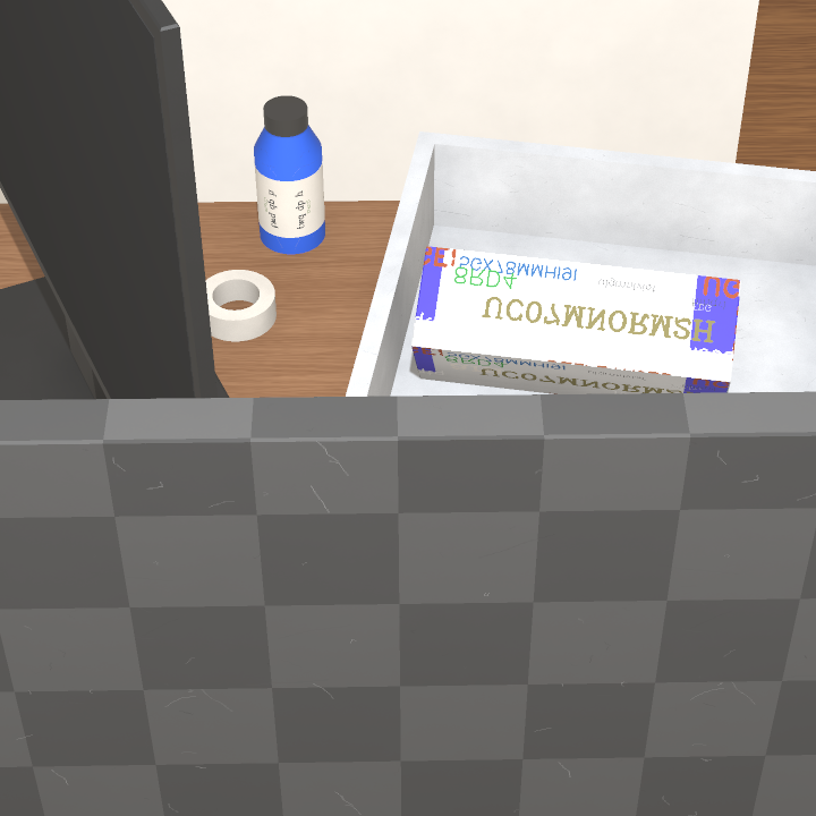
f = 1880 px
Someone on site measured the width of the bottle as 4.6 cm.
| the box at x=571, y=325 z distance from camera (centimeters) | 117.4 |
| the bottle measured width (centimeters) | 4.6 |
